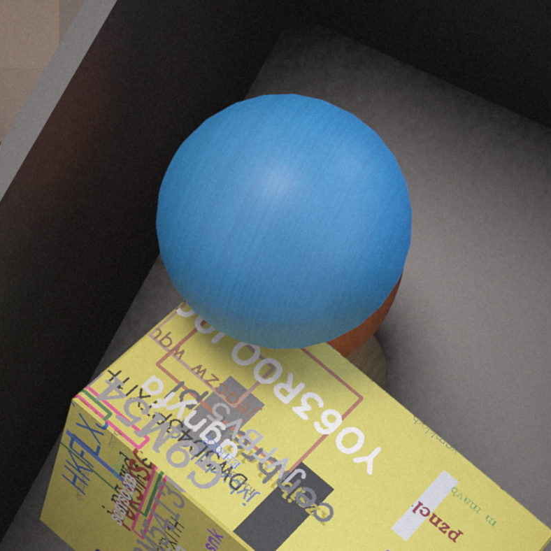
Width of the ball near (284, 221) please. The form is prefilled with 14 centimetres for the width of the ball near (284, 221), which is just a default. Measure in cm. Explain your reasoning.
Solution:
Depth ≈ 47.9 cm
Edge pixels: (156, 221), (411, 221)
Size in the image = 411 − 156 = 255 px
Focal length ≈ 1830 px
Real size = depth × size in the image / focal length = 47.9 × 255 / 1830 = 6.7 cm
